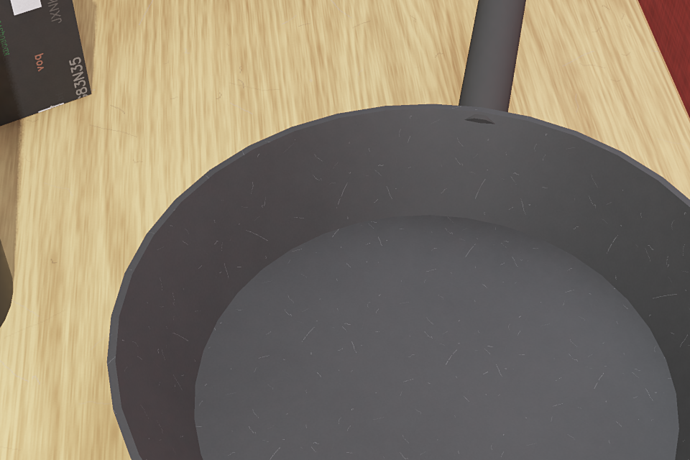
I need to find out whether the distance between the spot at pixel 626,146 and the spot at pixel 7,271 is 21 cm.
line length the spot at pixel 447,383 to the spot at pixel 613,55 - 22.7 cm.
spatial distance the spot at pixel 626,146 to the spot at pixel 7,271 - 28.5 cm.
